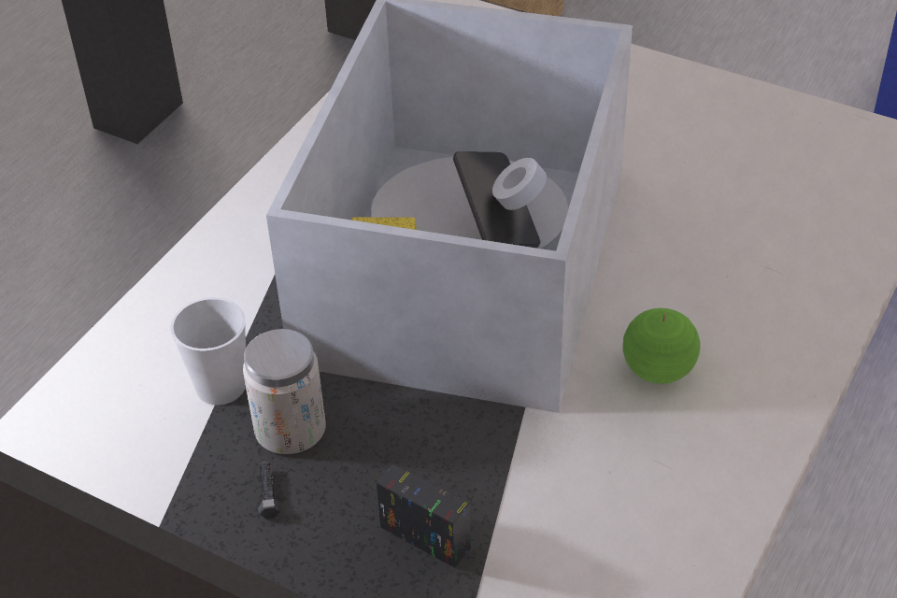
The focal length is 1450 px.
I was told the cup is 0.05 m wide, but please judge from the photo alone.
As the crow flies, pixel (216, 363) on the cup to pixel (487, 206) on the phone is 0.35 m.
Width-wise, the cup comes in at 0.07 m.
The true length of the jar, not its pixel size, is 0.13 m.
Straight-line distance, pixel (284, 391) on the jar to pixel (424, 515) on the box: 0.19 m.
